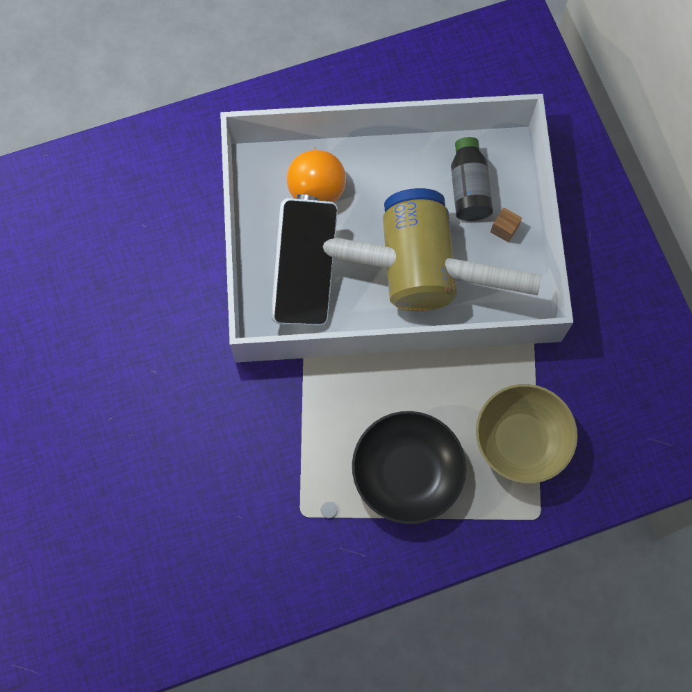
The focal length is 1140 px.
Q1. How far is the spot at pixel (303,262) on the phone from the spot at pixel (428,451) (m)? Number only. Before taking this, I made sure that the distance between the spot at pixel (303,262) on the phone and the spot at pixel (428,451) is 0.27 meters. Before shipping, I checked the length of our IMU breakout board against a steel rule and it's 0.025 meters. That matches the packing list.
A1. 0.27

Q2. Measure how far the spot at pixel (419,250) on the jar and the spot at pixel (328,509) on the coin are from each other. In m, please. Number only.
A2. 0.32

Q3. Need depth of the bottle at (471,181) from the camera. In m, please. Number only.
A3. 1.41

